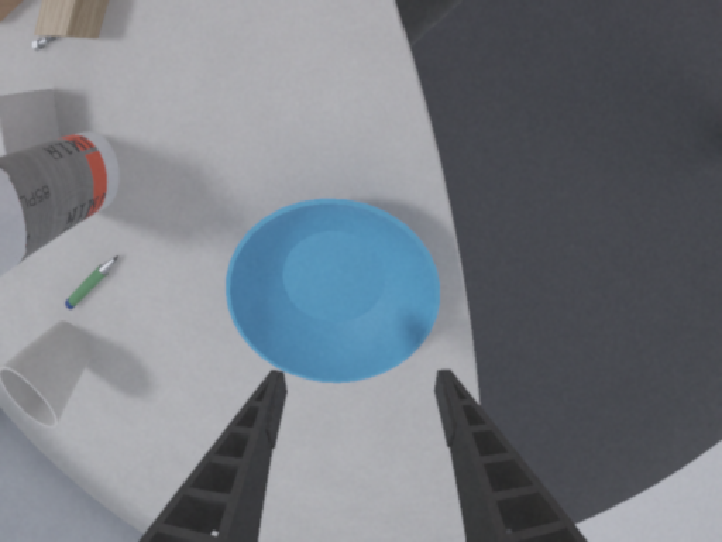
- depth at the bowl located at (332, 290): 24 centimetres.
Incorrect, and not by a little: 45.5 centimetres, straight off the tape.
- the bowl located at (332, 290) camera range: 45.5 centimetres.
